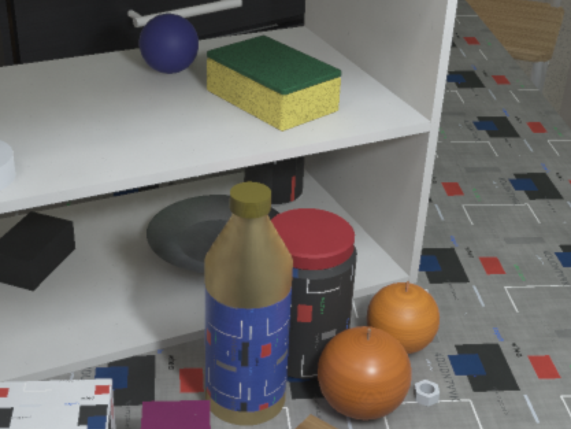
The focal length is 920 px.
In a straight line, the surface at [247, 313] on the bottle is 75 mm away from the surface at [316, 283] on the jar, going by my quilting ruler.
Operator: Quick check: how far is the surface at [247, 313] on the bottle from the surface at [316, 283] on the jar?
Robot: 75 mm.
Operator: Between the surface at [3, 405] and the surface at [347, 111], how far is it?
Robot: About 386 mm.
